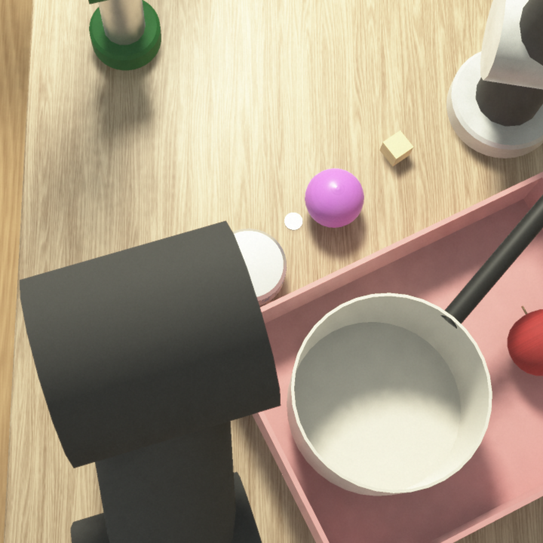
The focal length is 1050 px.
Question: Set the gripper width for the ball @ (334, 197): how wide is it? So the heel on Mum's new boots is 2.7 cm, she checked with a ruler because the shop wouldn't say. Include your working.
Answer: Depth ~ 116.6 cm
Endpoints: (313, 218), (354, 177)
Apparent span = sqrt((354 - 313)**2 + (218 - 177)**2) = 58 px
True span = depth * apparent span / focal length = 116.6 * 58 / 1050 = 6.4 cm
